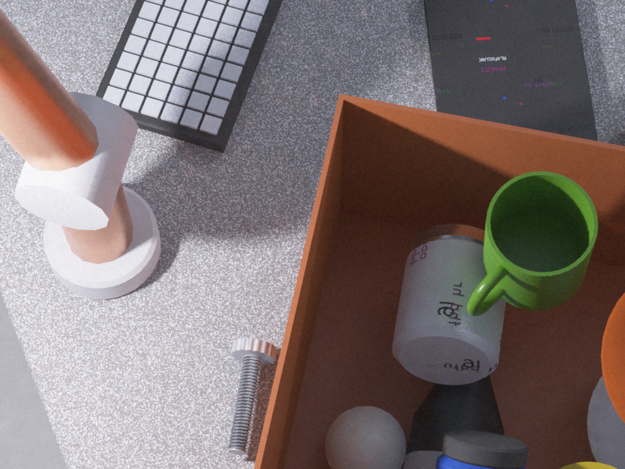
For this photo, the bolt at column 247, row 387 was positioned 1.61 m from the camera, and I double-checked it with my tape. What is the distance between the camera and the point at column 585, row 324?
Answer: 1.66 m
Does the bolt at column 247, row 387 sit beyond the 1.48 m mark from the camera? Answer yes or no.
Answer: yes
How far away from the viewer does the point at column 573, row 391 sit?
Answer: 1.63 m
